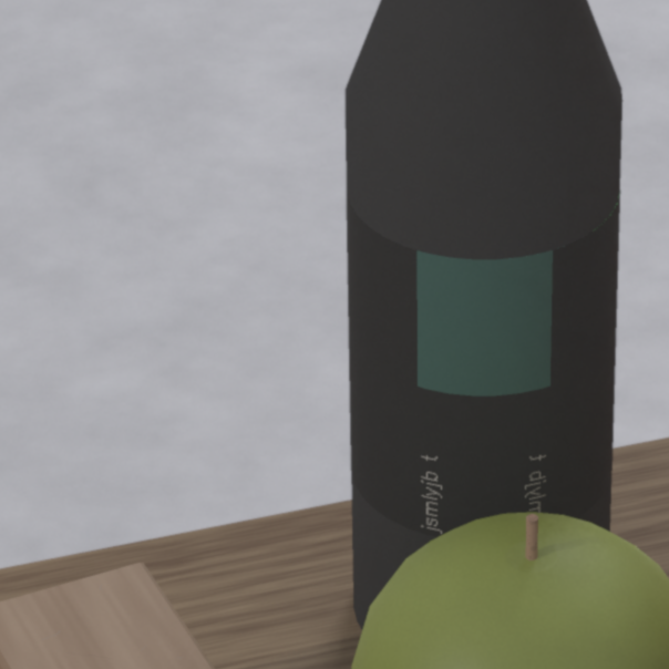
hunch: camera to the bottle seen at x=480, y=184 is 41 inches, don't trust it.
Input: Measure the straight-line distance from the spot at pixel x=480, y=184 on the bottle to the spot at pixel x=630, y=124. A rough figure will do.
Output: 66 inches.
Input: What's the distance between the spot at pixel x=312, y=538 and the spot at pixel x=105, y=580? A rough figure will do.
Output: 4 inches.
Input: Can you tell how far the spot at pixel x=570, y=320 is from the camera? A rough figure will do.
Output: 33 inches.
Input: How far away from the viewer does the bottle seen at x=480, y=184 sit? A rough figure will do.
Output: 32 inches.
